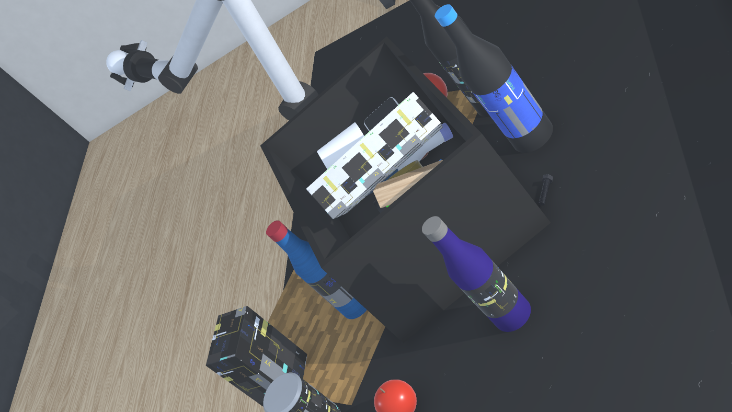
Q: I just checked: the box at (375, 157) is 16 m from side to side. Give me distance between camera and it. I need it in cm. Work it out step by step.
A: 16 m can't be right, so I'll go by the picture.
Physical size ≈ 6.7 cm
Endpoints: (360, 140), (390, 174)
Size in the image = √((390 − 360)² + (174 − 140)²) = 45 px
Focal length ≈ 890 px
Distance from the camera = focal length × physical size / size in the image = 890 × 6.7 / 45 = 132.5 cm
